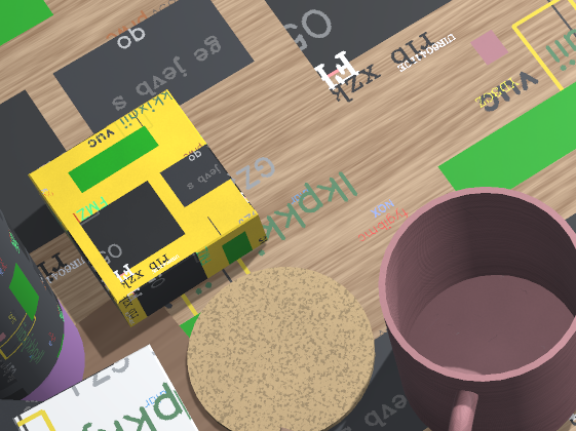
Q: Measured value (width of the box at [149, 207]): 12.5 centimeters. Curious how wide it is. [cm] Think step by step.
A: Actual size = 12.5 cm (given)
So the width is 12.5 cm.
